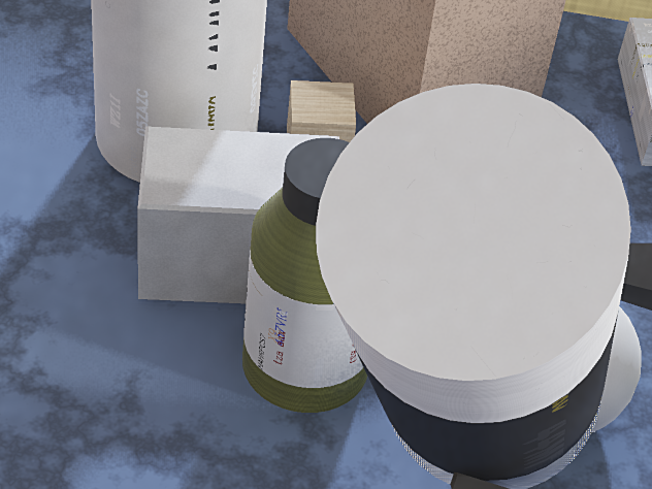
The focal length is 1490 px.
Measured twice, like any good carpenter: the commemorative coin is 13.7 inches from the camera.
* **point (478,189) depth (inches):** 11.3
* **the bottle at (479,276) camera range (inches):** 11.1
